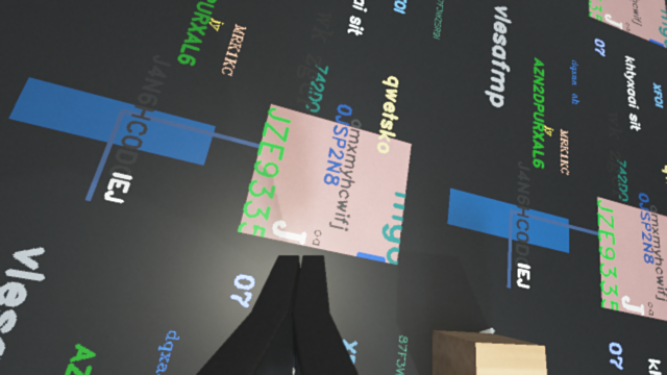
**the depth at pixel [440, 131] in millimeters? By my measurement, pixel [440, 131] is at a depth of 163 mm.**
163 millimeters.

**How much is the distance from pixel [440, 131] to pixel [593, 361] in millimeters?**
123 millimeters.

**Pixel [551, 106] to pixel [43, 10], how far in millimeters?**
232 millimeters.

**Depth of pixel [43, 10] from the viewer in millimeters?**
130 millimeters.

